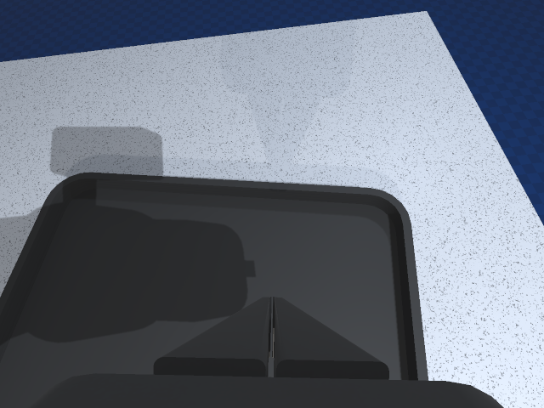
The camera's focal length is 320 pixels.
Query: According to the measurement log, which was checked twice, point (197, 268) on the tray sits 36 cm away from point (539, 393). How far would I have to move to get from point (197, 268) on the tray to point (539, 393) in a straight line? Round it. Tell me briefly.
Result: Straight line: 36 cm.
